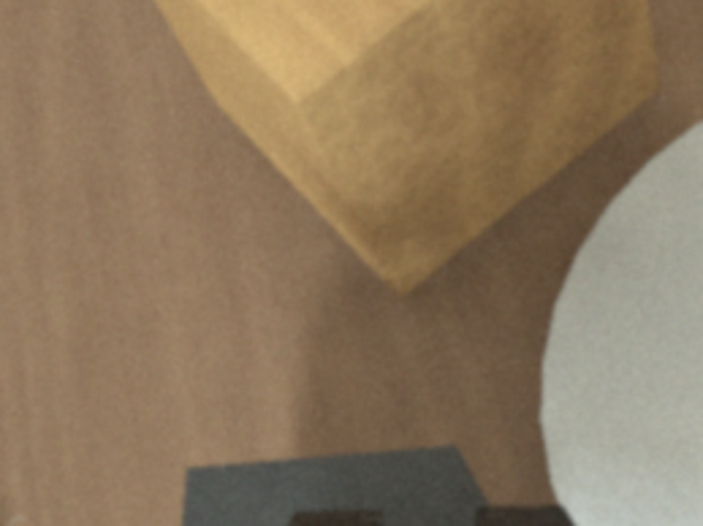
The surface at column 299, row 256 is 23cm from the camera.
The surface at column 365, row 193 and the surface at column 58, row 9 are 9.9cm apart.
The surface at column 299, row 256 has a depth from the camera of 23cm.
